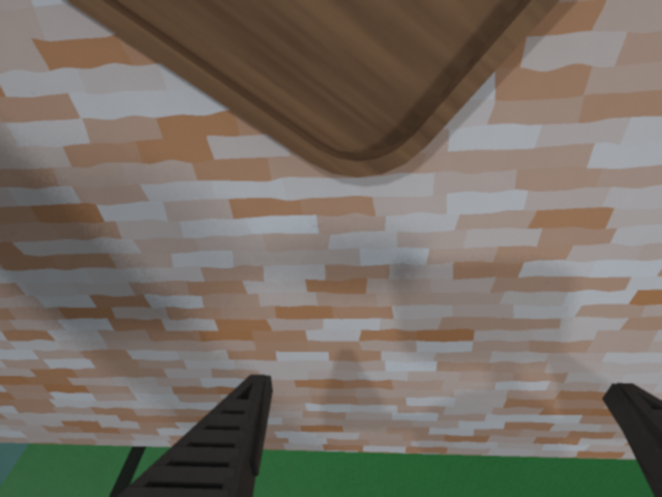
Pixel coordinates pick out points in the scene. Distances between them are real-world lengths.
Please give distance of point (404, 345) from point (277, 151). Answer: about 5.5 inches
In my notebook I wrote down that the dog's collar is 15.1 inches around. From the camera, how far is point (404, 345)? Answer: about 9.2 inches
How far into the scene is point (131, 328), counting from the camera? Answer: about 9.4 inches
